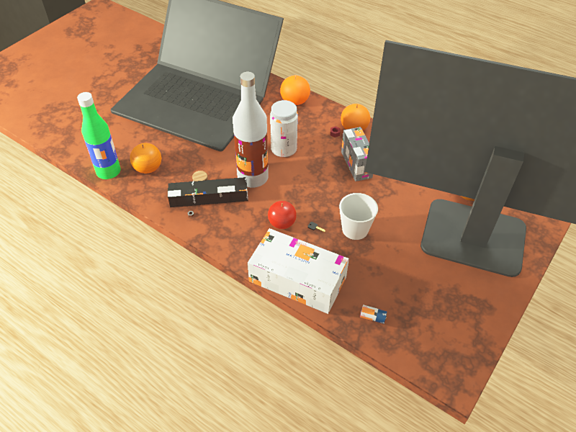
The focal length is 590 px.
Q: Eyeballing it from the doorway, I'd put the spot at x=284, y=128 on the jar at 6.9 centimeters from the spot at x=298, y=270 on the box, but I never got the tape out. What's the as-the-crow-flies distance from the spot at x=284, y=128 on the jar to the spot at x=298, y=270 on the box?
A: 39.4 centimeters.
